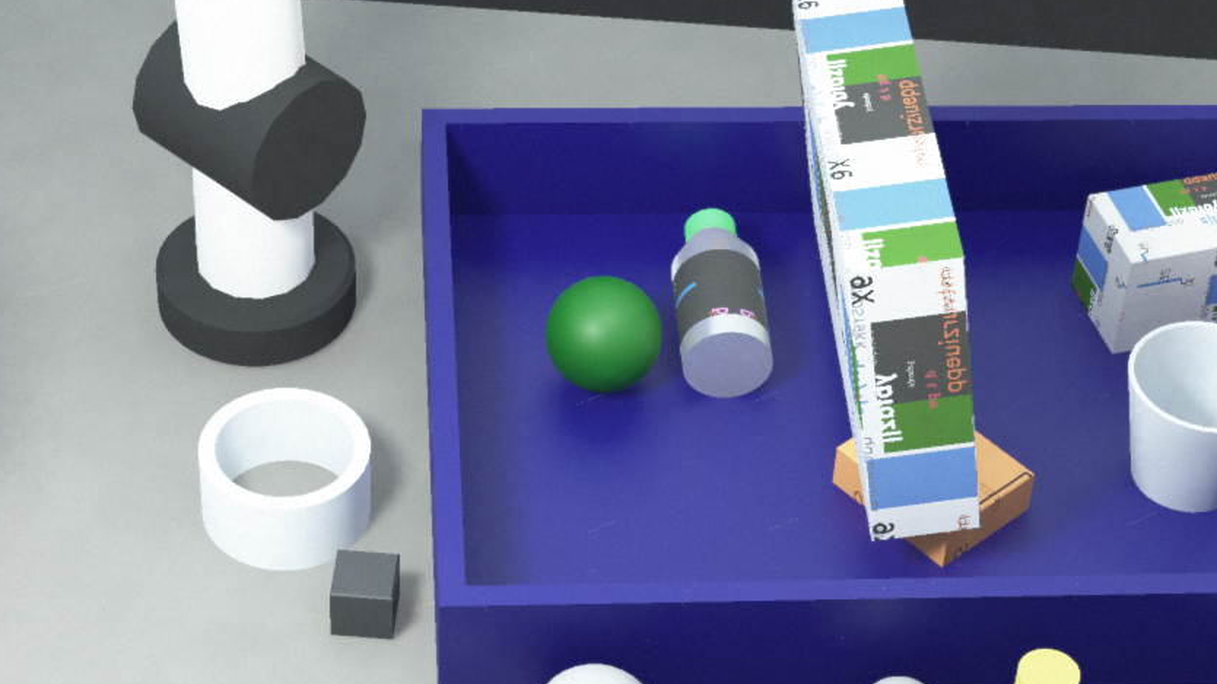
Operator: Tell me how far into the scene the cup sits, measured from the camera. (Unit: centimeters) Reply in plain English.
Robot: The cup sits about 182 cm away.
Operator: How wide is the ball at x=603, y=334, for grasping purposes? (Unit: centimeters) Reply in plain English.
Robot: The ball at x=603, y=334: about 7 cm.
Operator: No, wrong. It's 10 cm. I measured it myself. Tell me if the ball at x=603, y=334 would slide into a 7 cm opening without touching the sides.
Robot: Nope.
